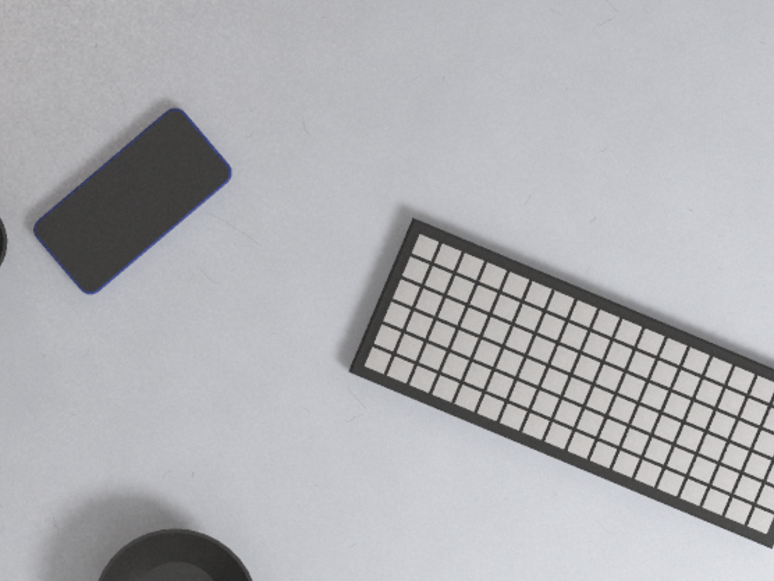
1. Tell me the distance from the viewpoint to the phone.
About 2.79 metres from the camera.
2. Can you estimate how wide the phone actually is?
It's about 0.07 metres across.
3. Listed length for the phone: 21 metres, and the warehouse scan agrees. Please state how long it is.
That 21 metres doesn't fit this picture. I'd estimate 0.15 metres.
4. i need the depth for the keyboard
The camera is 2.79 metres from the keyboard.
